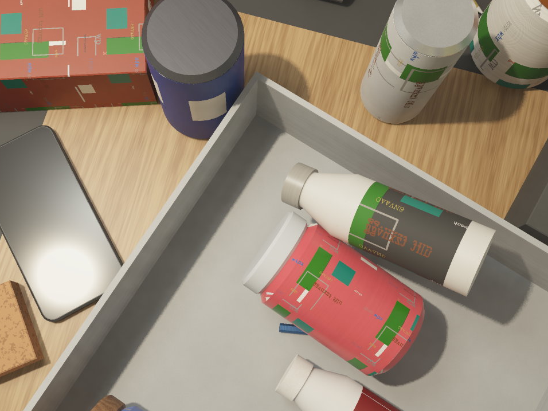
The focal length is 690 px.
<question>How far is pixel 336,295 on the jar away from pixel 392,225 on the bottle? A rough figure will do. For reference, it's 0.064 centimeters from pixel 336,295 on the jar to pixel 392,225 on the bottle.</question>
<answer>0.064 centimeters can't be right. It looks like about 6 centimeters.</answer>
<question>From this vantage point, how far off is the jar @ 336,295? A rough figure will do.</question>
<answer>44 centimeters</answer>
